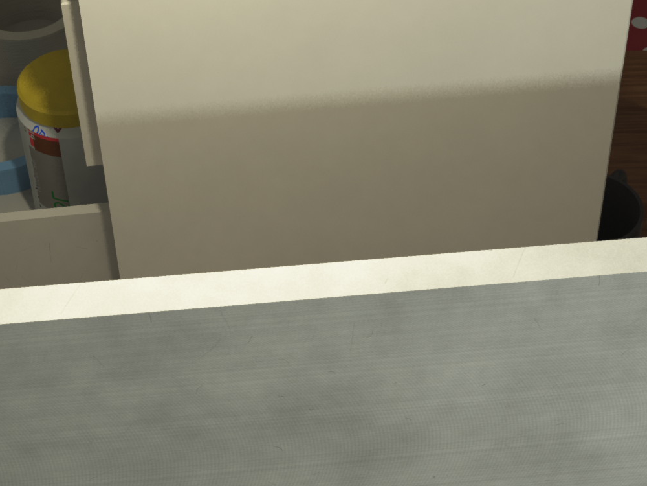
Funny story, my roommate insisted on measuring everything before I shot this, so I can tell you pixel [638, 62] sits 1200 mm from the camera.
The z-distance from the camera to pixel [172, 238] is 808 mm.
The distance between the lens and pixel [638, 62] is 1200 mm.
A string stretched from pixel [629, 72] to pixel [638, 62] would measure 14 mm.
